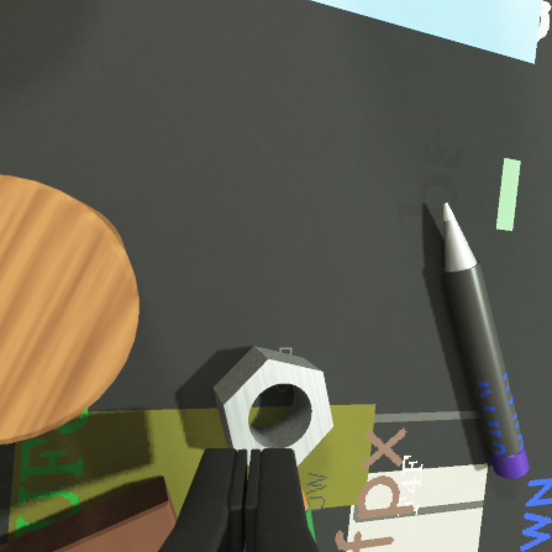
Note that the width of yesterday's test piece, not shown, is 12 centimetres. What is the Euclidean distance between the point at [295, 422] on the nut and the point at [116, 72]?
12 centimetres

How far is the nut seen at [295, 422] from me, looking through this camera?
16 centimetres

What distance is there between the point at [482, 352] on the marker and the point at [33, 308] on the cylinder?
16 centimetres

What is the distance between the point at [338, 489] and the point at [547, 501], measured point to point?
10 centimetres

